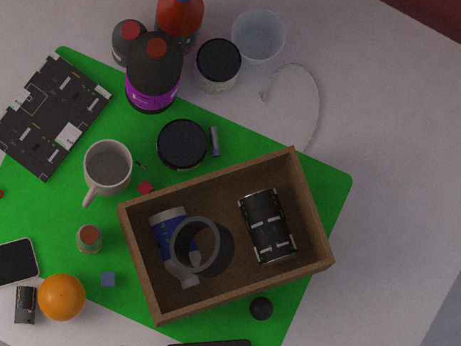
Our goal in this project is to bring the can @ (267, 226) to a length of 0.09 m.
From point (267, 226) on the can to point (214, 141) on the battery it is 0.18 m.
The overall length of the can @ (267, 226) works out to 0.12 m.
